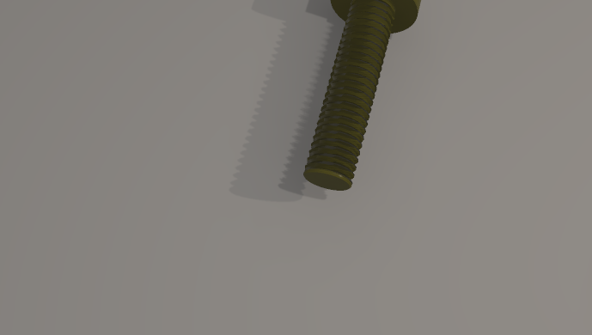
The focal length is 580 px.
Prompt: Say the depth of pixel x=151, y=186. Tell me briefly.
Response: The distance from the camera to pixel x=151, y=186 is 23.5 cm.

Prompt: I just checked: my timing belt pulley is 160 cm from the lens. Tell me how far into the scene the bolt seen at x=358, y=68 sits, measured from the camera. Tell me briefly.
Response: Seen from the camera, the bolt seen at x=358, y=68 lies at a depth of 23 cm.

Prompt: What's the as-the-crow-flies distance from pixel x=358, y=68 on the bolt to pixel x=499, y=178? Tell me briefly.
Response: The segment joining pixel x=358, y=68 on the bolt and pixel x=499, y=178 has a length of 8.3 cm.

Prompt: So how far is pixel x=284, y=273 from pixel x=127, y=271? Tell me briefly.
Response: The vector from pixel x=284, y=273 to pixel x=127, y=271 has a length of 6 cm.

